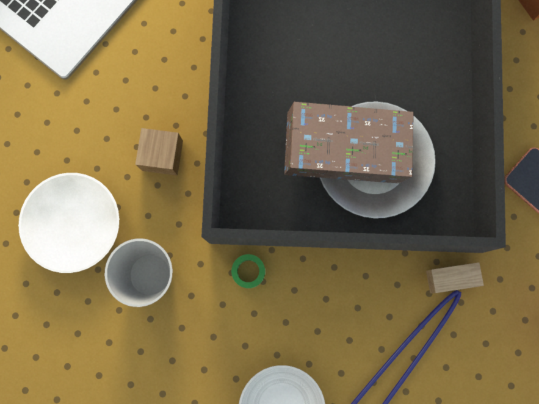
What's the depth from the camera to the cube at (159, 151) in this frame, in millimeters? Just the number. 1081
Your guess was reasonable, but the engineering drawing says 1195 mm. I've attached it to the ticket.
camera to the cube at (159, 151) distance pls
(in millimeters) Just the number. 1195
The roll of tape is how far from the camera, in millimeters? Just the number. 1201
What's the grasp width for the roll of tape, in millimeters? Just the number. 53
